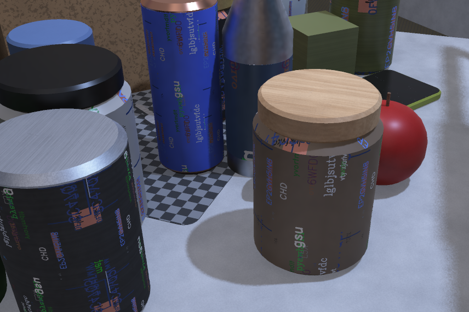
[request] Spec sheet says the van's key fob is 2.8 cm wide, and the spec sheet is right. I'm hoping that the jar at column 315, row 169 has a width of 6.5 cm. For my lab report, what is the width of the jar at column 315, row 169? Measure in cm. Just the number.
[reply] 7.3
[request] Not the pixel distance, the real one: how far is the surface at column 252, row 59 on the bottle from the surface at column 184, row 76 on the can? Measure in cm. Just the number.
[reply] 5
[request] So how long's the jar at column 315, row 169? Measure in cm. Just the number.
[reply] 12.6
